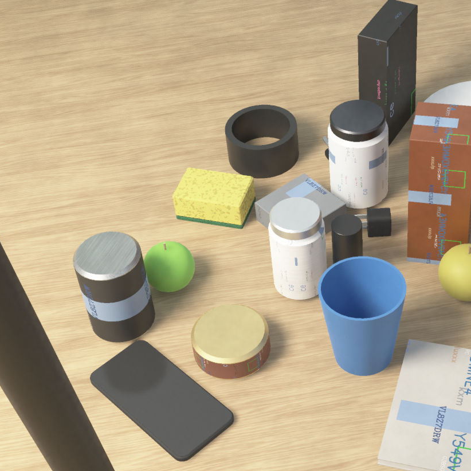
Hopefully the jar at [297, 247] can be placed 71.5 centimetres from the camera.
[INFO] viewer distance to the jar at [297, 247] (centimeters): 116.7
